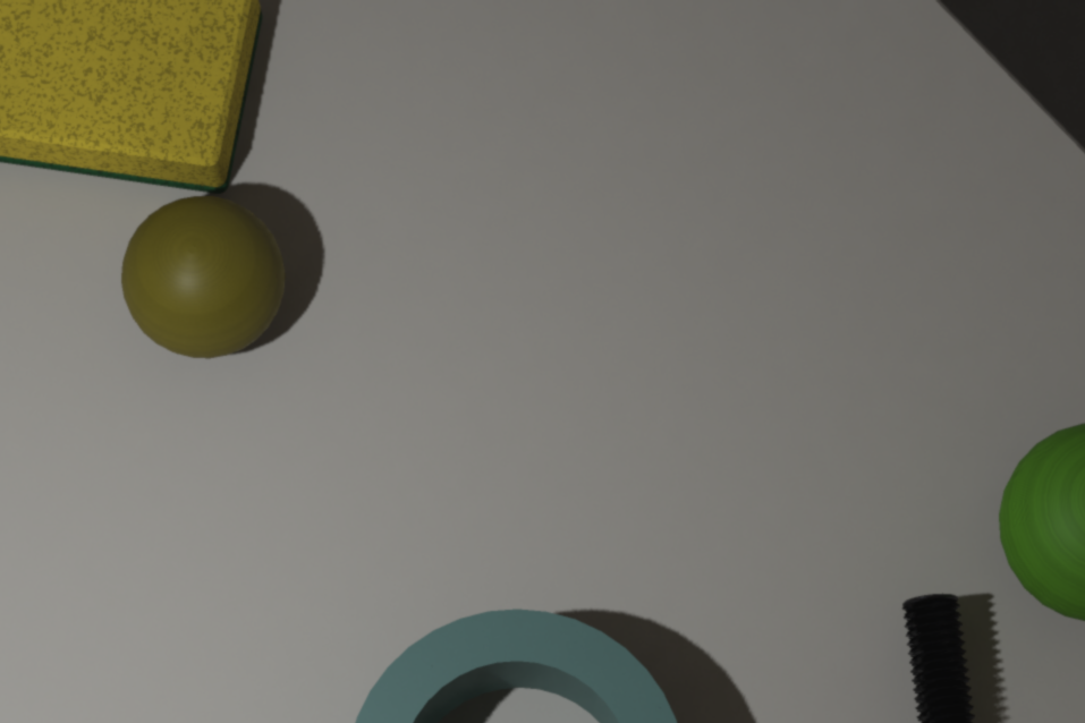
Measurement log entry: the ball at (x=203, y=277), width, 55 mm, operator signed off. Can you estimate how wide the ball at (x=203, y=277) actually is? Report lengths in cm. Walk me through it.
Actual span ~ 5.5 cm (given)
So the width is 5.5 cm.
